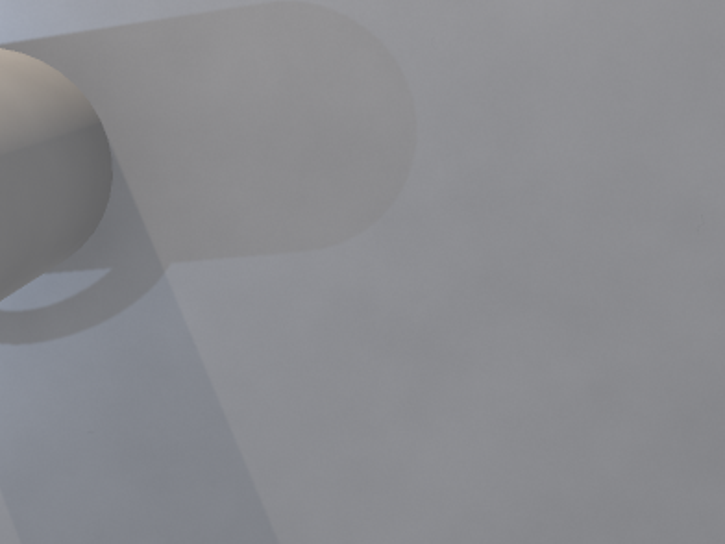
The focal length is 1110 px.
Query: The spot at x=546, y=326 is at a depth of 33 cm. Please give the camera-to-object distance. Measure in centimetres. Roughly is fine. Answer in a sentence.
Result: The camera sees the spot at x=546, y=326 at a depth of 33 cm.
